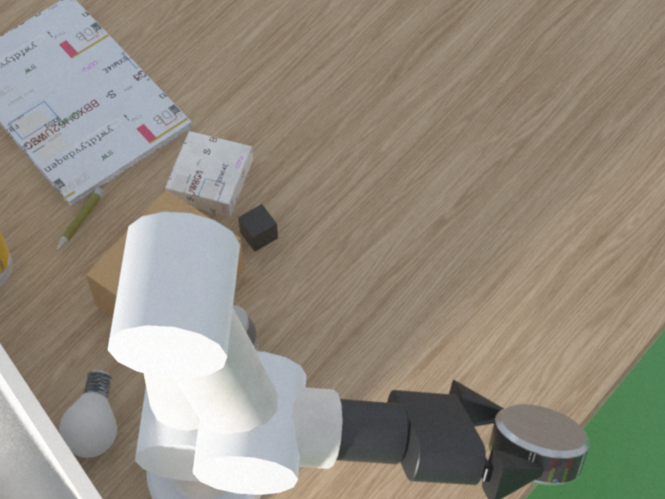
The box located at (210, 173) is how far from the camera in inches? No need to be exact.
~58 in
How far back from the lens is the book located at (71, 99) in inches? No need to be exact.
~61 in
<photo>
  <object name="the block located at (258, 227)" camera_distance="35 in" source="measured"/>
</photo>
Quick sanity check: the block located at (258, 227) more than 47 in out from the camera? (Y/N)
N
